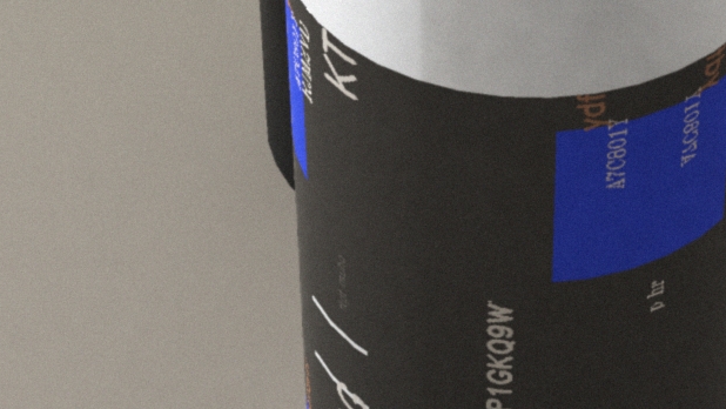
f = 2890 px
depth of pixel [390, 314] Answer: Roughly 328 millimetres.
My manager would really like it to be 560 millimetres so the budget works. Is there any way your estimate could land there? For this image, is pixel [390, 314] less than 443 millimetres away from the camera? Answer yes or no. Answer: Yes.
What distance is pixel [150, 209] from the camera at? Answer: Roughly 424 millimetres.
